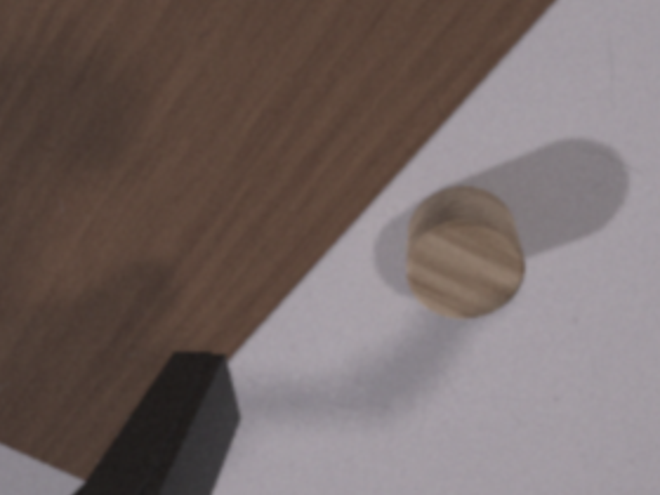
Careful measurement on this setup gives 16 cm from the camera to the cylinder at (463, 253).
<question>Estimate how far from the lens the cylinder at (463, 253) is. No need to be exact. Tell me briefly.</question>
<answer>16 cm.</answer>
